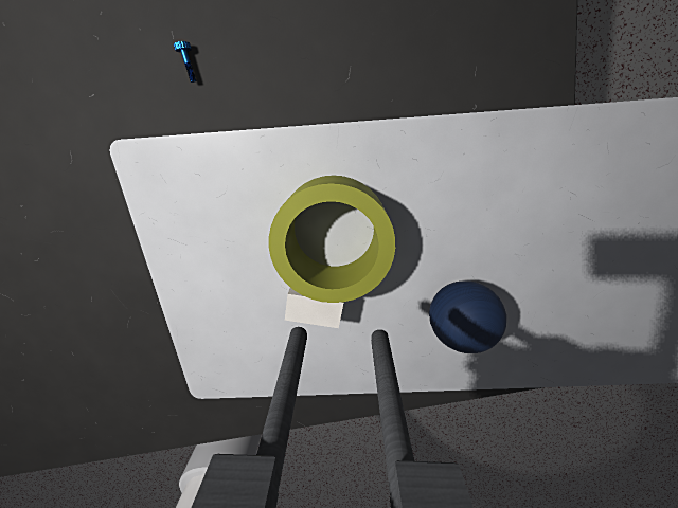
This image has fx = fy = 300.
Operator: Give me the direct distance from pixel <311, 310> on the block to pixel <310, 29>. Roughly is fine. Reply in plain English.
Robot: The distance from pixel <311, 310> on the block to pixel <310, 29> is 23 centimeters.
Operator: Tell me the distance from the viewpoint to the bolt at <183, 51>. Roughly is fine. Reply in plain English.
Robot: The distance from the camera to the bolt at <183, 51> is 23 centimeters.
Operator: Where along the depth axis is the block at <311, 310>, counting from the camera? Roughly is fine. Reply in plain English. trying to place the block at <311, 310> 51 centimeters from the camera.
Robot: The block at <311, 310> has a depth from the camera of 28 centimeters.
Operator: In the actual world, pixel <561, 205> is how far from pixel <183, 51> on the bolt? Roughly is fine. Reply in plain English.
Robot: Measured in 3D, the distance from pixel <183, 51> on the bolt to pixel <561, 205> is 34 centimeters.
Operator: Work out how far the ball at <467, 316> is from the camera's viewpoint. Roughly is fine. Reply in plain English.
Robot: Measured from the camera, the ball at <467, 316> is 25 centimeters away.
